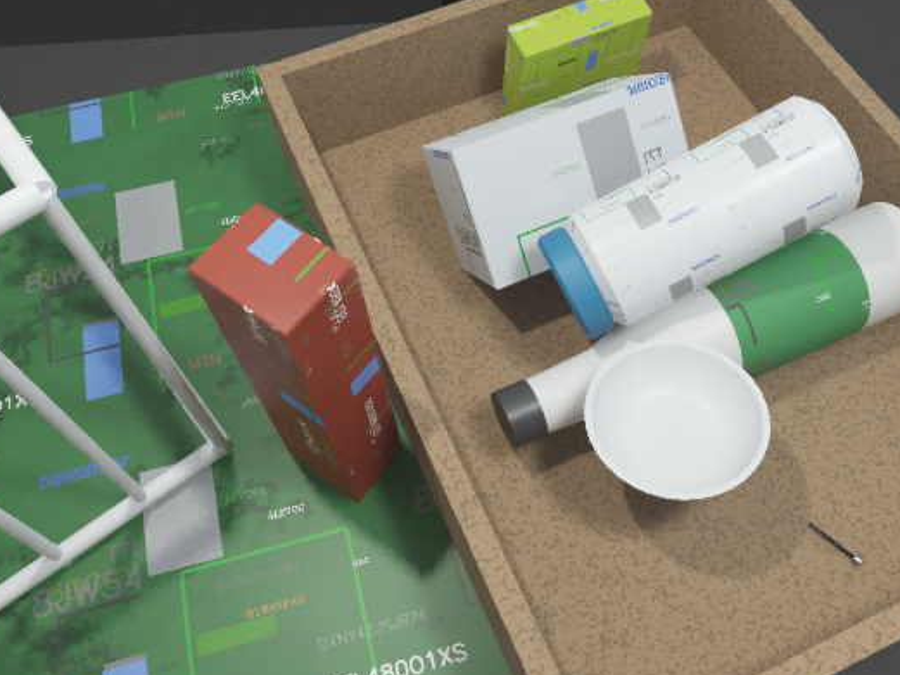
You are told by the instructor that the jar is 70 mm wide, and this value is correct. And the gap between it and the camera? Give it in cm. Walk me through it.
Actual size = 7.0 cm (given)
Opposite edges: (676, 159), (734, 270)
Size in the image = √((734 − 676)² + (270 − 159)²) = 125 px
Focal length ≈ 900 px
Distance from the camera = focal length × actual size / size in the image = 900 × 7.0 / 125 = 50.4 cm
